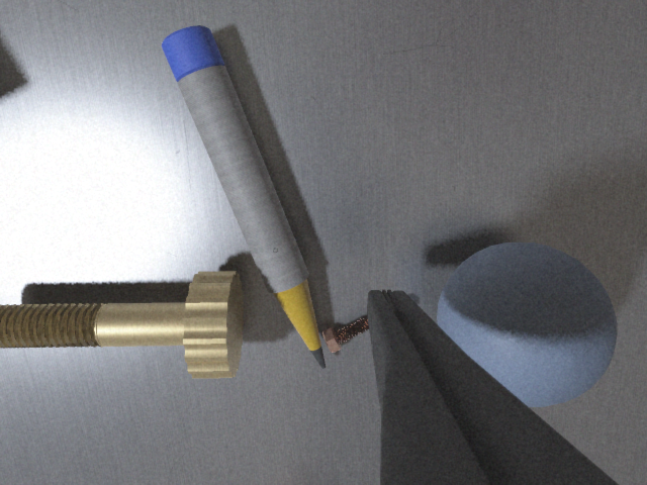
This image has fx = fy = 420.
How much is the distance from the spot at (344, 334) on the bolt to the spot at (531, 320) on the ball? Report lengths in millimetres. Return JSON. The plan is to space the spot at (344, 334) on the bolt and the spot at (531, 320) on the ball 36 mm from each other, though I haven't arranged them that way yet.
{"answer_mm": 72}

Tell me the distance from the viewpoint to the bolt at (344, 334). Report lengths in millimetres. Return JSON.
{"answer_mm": 170}

